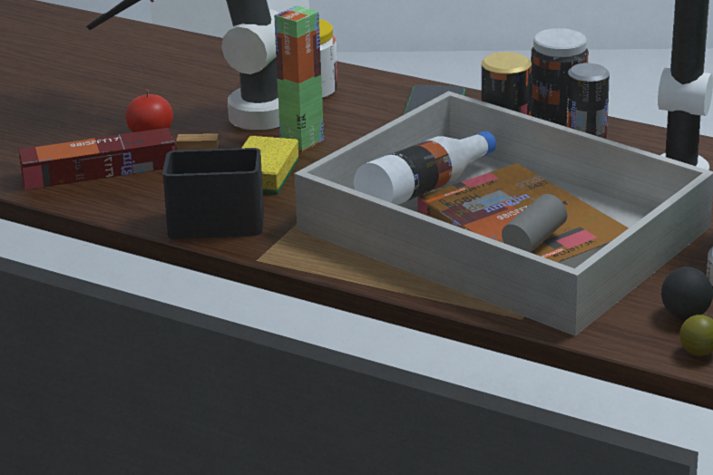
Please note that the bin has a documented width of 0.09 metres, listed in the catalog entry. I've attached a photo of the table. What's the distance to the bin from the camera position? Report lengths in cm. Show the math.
Actual size = 9.0 cm (as stated)
Edge pixels: (164, 195), (262, 191)
Apparent size = sqrt((262 - 164)^2 + (195 - 191)^2) = 98 px
Focal length: about 1610 px
Distance from the camera = focal length * actual size / apparent size = 1610 * 9.0 / 98 = 147.9 cm
